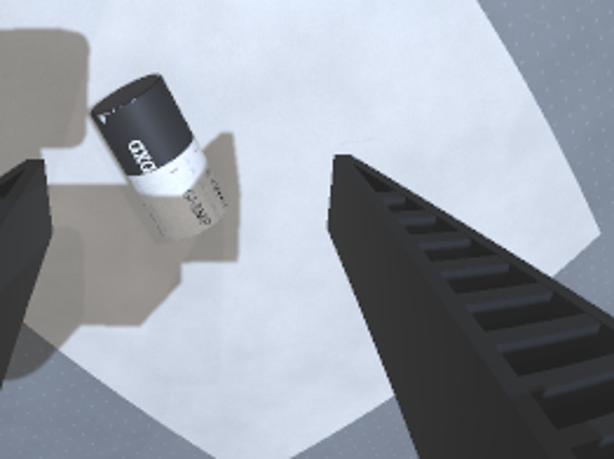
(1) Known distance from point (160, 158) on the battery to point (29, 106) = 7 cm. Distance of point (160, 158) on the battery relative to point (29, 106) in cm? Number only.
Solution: 7
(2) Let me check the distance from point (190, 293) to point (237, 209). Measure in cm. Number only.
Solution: 5.5
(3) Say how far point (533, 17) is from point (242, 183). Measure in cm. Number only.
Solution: 16.7
